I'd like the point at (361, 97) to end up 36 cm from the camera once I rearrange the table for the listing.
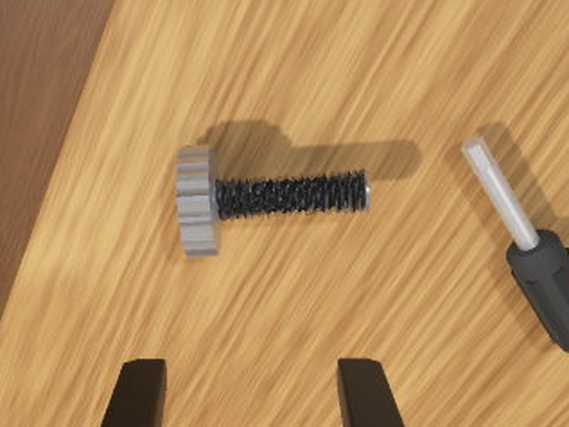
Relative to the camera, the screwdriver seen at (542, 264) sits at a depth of 26.9 cm.
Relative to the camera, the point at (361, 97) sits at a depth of 25.7 cm.
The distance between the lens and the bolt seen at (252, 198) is 24.8 cm.
